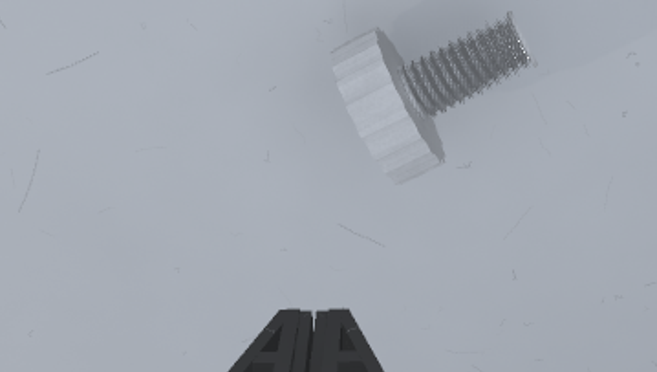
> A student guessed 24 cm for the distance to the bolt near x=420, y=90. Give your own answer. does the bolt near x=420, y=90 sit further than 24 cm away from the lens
No
